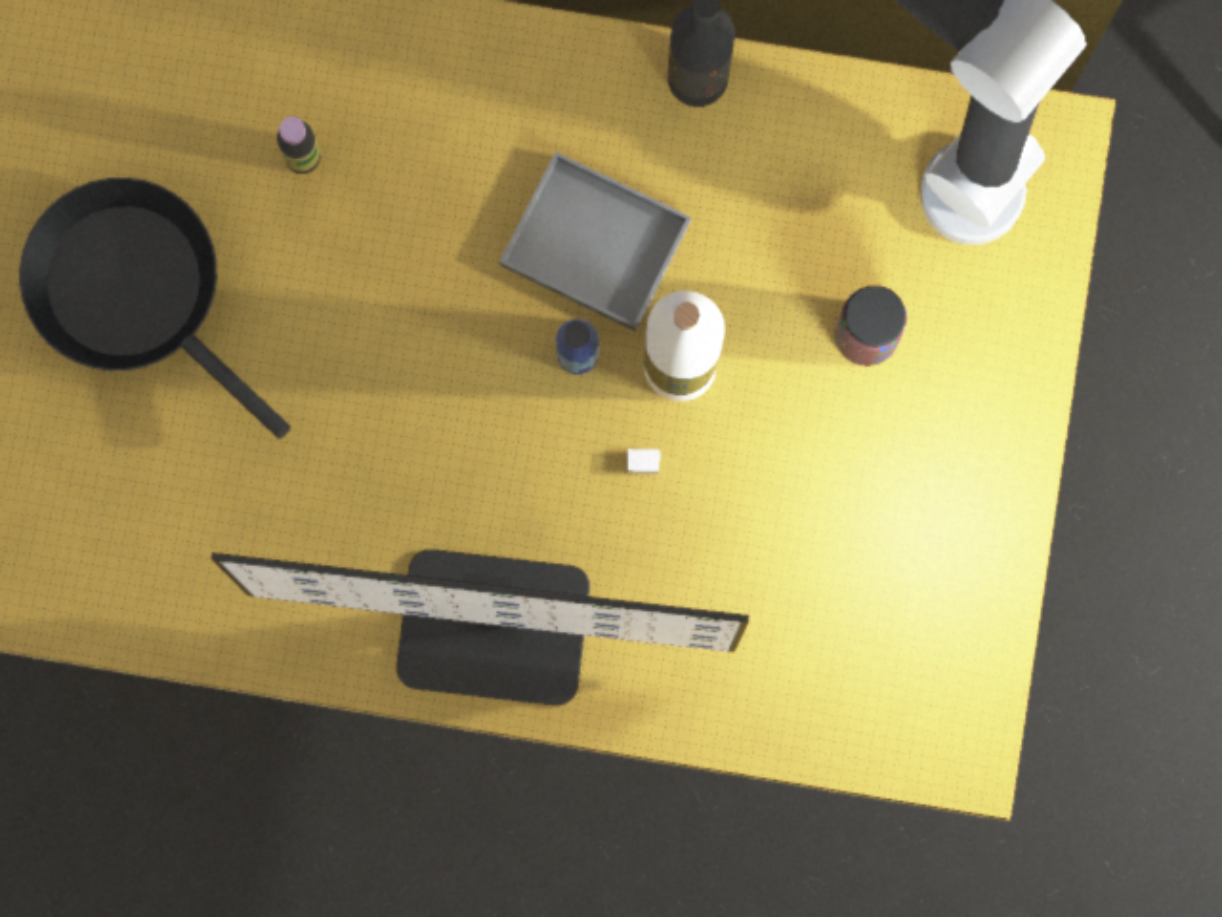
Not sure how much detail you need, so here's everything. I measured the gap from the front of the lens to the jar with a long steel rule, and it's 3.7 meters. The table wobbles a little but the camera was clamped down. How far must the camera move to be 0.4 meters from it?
3.3 meters.
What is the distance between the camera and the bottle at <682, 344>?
3.55 meters.
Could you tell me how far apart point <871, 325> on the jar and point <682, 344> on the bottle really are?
0.27 meters.
